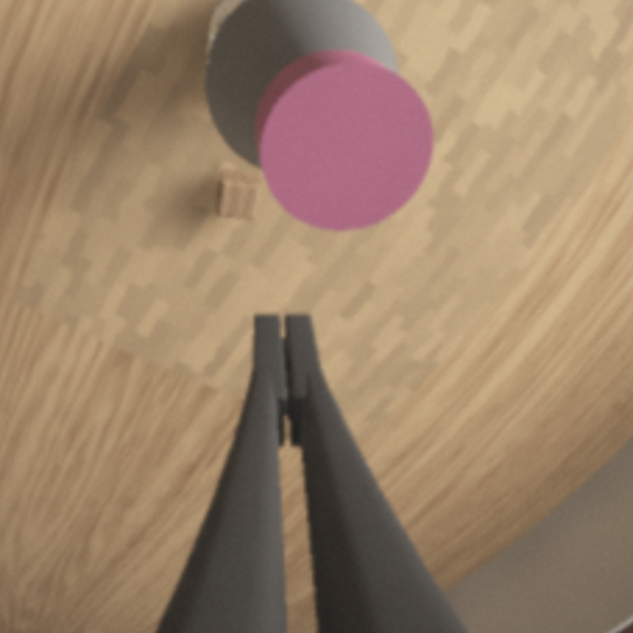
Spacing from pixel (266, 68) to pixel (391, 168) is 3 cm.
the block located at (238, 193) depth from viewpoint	21 cm
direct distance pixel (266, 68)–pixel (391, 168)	3 cm
